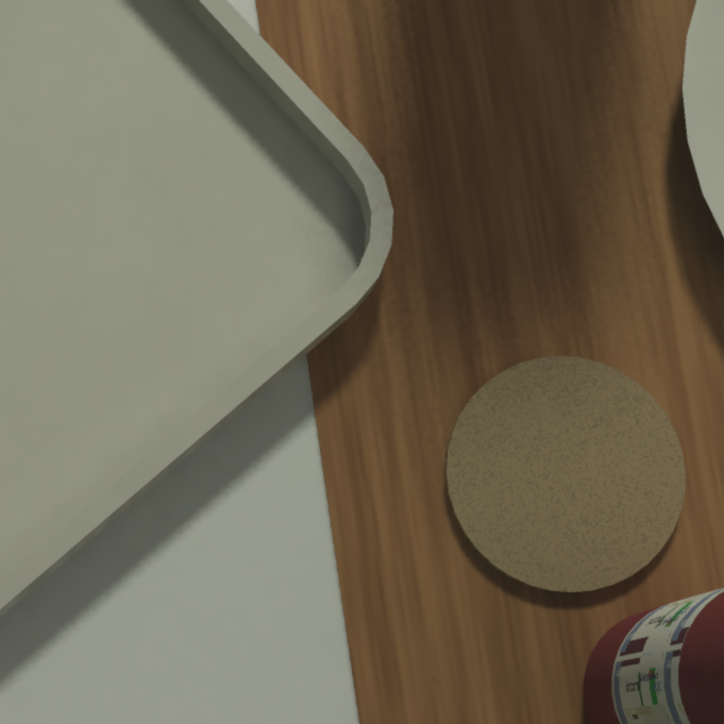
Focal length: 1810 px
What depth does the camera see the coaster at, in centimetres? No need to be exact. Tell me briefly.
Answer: 66 centimeters.
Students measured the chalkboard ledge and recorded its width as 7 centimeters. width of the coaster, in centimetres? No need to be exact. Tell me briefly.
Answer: Roughly 9 centimeters.
